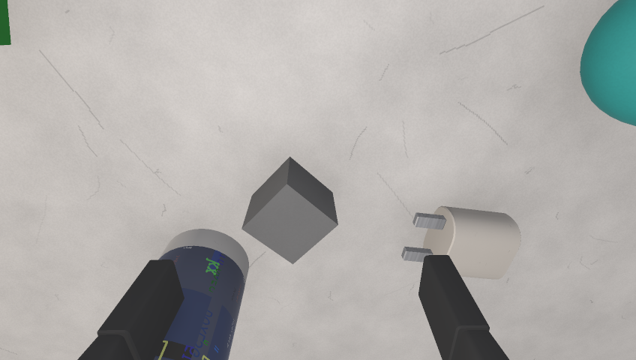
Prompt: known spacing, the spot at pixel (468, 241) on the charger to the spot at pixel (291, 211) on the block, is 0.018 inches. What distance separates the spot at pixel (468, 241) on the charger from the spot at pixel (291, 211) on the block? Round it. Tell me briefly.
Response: About 3 inches, going by the photo. Is 0.018 inches a typo?

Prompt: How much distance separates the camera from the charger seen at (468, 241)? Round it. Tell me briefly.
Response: Close to 6 inches.

